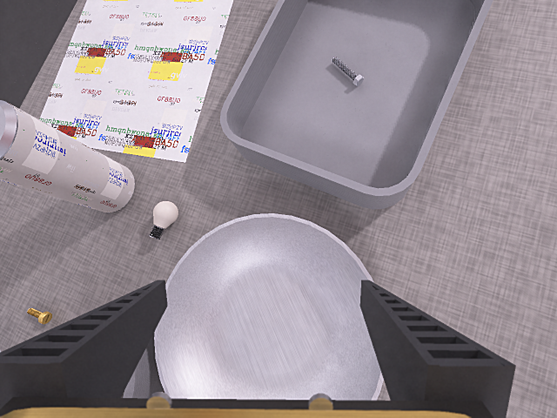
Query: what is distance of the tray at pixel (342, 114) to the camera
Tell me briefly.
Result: The tray at pixel (342, 114) sits about 30.4 centimeters away.
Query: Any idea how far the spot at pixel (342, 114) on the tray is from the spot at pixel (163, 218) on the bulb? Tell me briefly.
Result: I get 19.7 centimeters.
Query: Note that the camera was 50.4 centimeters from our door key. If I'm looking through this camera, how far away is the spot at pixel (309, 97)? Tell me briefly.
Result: Somewhere near 31.6 centimeters.
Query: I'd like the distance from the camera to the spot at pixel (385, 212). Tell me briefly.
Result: The depth is 27.8 centimeters.
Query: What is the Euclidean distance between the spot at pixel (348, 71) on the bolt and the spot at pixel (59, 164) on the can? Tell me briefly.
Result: Just about 26.4 centimeters.
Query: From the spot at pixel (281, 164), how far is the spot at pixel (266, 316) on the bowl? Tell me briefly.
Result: Around 13.2 centimeters.
